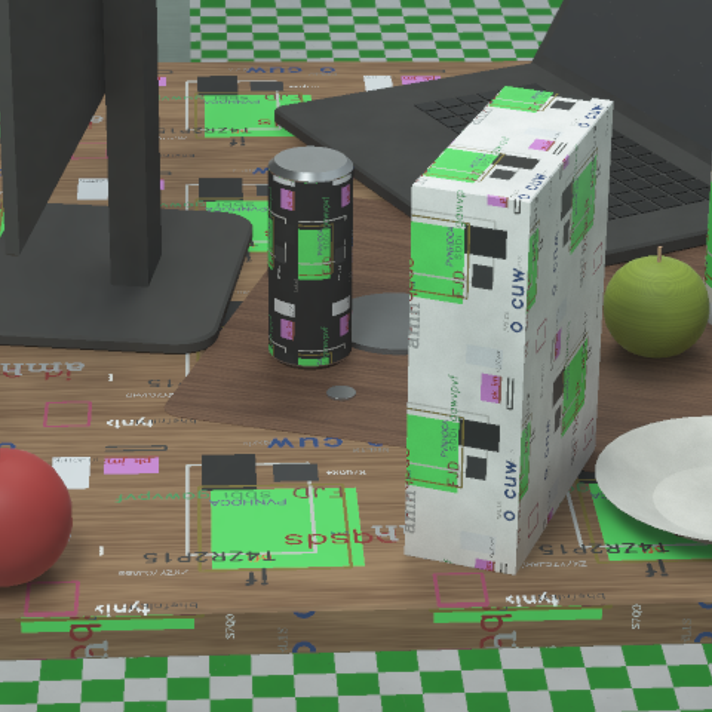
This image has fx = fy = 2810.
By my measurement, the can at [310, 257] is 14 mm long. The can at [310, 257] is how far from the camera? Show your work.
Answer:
14 mm can't be right, so I'll go by the picture.
True span ≈ 14.0 cm
Edges: (310, 147), (310, 368)
Span in pixels = 368 - 147 = 221 px
Depth = focal length · true span / span in pixels = 2810 · 14.0 / 221 = 178.0 cm
